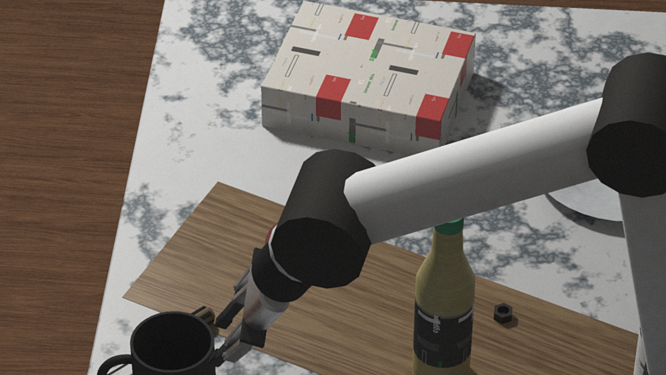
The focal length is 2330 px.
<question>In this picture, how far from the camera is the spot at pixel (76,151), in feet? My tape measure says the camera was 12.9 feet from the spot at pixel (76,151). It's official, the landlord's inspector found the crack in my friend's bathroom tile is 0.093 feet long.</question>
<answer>12.9 feet.</answer>
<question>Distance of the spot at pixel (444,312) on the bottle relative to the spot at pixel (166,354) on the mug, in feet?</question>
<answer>Roughly 1 foot.</answer>
